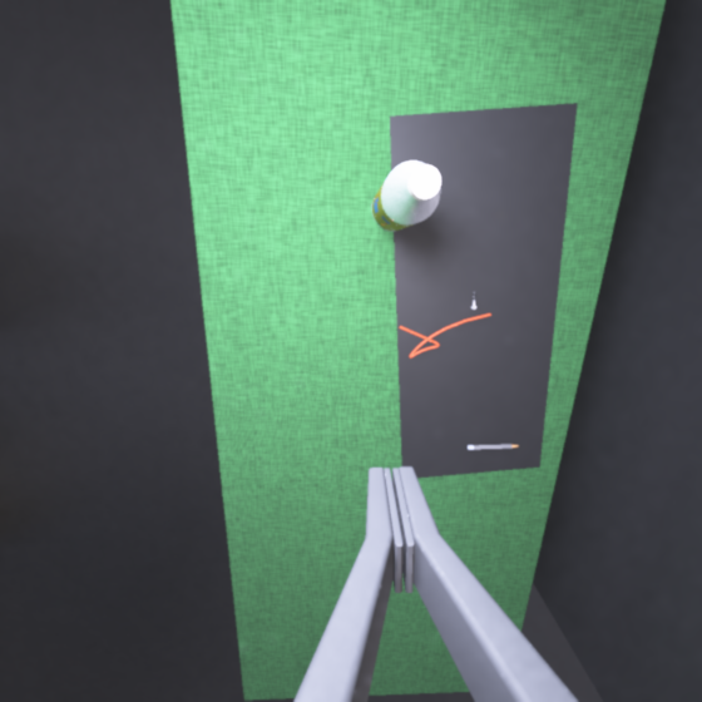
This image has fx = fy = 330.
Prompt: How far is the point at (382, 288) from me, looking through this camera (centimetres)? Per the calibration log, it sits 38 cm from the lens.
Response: 38 cm

